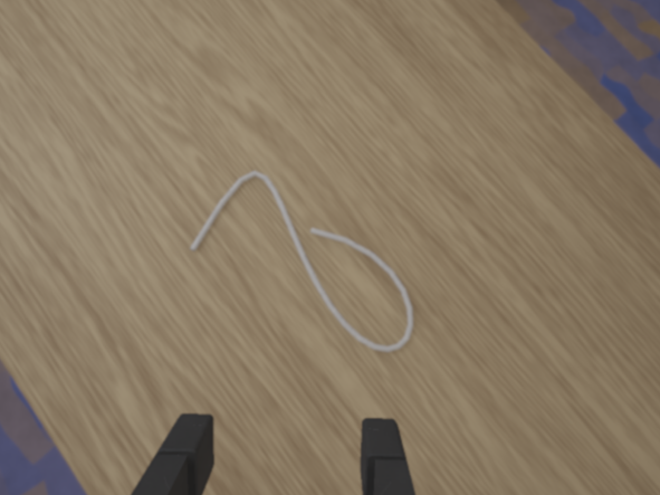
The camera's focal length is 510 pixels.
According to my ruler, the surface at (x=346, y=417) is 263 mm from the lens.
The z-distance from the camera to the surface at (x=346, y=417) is 263 mm.
